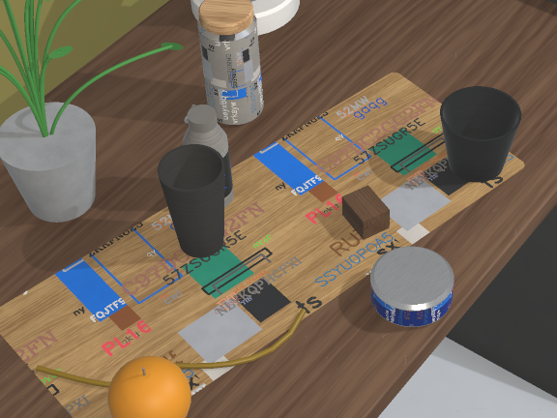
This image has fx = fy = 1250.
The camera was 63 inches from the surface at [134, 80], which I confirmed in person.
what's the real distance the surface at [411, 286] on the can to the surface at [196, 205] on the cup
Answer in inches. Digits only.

9.5

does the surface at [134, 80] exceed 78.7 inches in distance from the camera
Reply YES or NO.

NO

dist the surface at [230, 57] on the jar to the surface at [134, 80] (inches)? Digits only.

7.8

